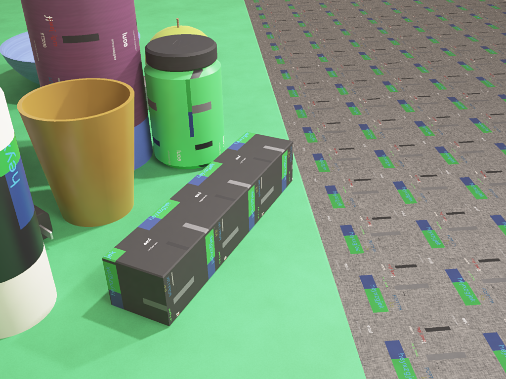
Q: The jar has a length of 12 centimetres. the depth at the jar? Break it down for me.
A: True size ≈ 12.0 cm (given)
Opposite edges: (181, 34), (187, 169)
Size in pixels = √((187 − 181)² + (169 − 34)²) = 135 px
Focal length ≈ 560 px
Depth = focal length × true size ÷ size in pixels = 560 × 12.0 ÷ 135 = 49.8 cm
